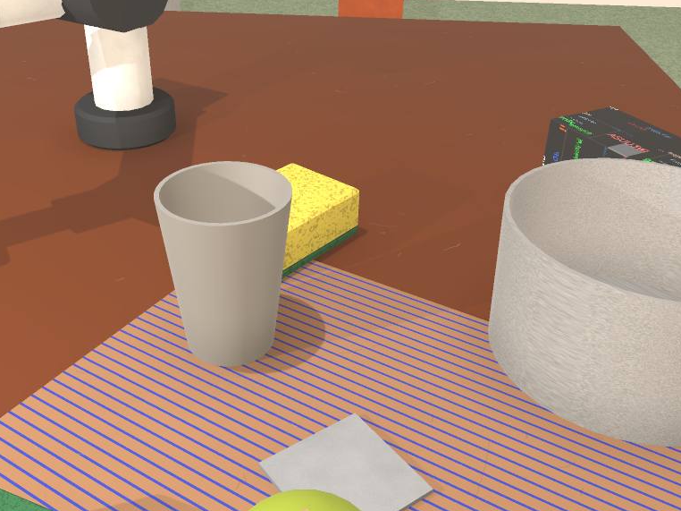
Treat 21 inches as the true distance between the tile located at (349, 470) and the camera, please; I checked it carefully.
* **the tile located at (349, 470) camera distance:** 21 inches
